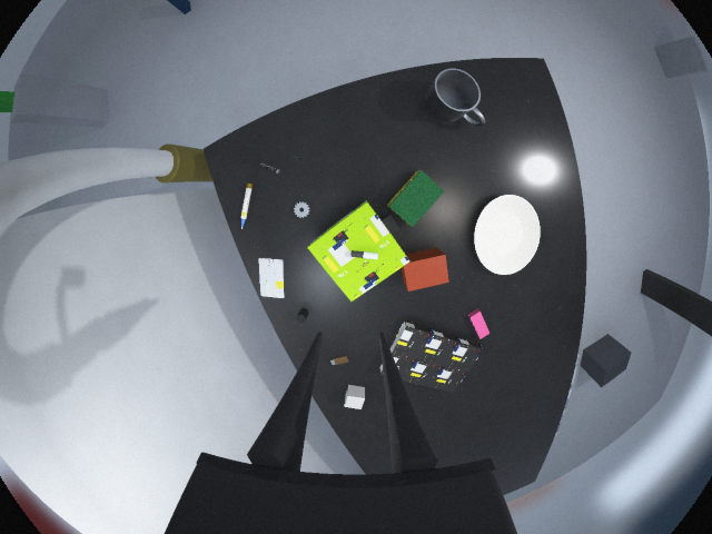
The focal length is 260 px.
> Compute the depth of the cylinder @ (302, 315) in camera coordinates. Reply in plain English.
Looks like 51.1 cm.
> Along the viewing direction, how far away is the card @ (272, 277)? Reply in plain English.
Its depth is about 51.9 cm.
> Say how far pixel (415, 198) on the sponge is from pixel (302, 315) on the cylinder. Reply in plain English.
Straight line: 31.6 cm.
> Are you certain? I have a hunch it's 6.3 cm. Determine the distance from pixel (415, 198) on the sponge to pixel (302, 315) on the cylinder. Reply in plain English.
The distance is about 31.6 cm.
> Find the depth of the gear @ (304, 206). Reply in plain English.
Roughly 46.8 cm.
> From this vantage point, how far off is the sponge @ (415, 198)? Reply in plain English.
Somewhere near 42.8 cm.
